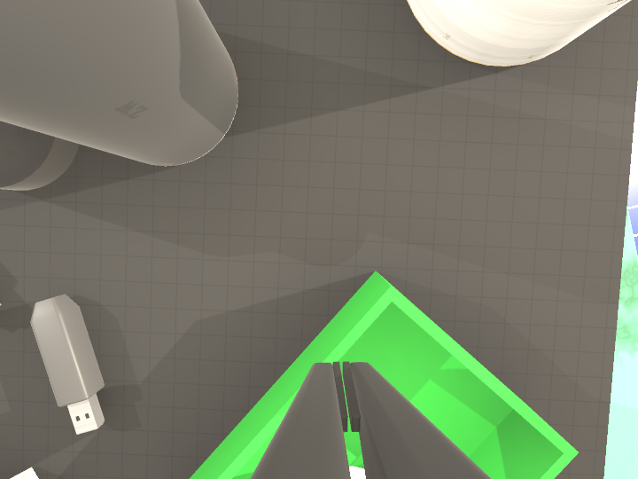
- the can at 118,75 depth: 8 centimeters
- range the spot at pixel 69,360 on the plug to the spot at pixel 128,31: 12.3 centimeters
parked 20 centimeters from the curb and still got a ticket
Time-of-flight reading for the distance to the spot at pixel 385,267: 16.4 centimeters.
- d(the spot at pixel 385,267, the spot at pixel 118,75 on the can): 11.2 centimeters
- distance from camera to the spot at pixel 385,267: 16.4 centimeters
